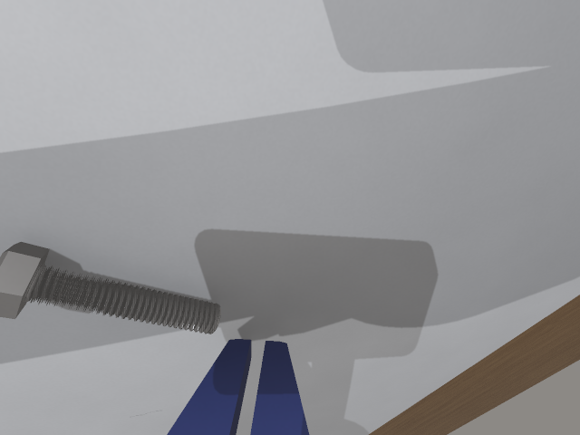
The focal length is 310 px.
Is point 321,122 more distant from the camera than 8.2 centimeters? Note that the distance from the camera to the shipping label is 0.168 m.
no
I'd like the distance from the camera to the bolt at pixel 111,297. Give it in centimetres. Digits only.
6.7
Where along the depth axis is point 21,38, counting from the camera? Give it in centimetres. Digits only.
4.4
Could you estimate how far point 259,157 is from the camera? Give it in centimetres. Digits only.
6.3
